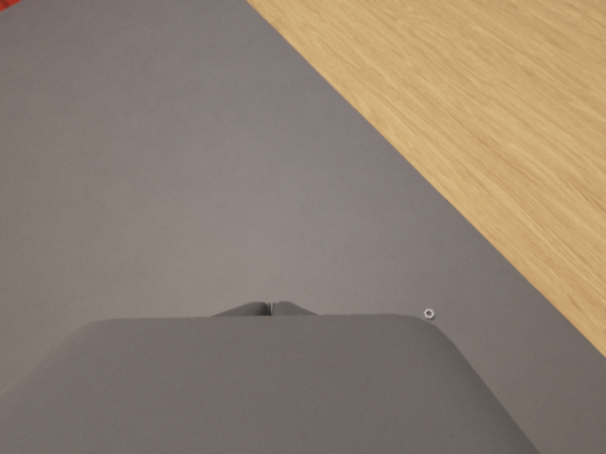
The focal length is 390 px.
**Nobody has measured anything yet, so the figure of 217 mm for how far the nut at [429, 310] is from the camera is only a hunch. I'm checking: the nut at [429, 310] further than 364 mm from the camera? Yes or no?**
yes

